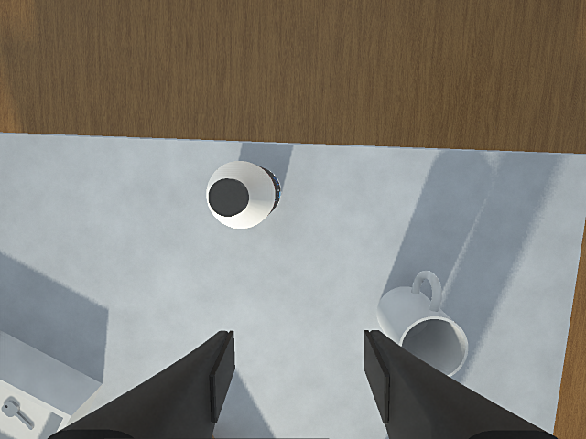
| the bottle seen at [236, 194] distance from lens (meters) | 0.241 |
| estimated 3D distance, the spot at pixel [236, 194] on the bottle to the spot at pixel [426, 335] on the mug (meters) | 0.328 |
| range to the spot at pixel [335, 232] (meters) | 0.417 |
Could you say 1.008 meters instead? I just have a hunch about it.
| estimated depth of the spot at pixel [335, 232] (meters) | 0.417 |
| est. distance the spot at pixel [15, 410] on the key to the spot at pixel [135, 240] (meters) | 0.313 |
